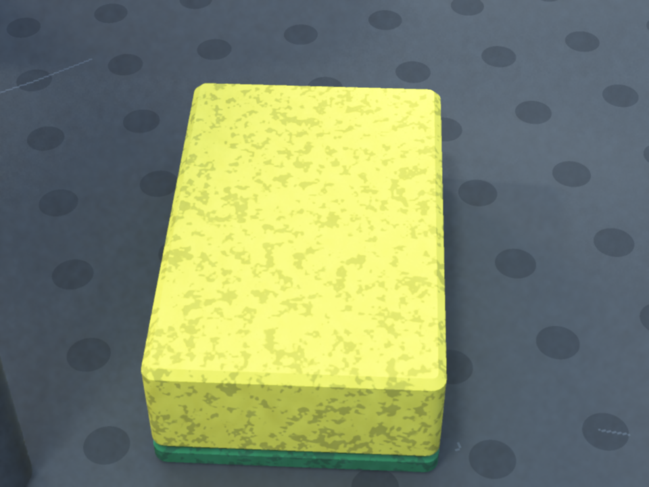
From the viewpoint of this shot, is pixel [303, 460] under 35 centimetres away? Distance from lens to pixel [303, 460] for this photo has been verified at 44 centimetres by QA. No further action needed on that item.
Nope
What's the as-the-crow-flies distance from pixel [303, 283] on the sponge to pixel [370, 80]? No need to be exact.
I get 18 centimetres.
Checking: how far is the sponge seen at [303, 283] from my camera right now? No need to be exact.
The depth is 44 centimetres.
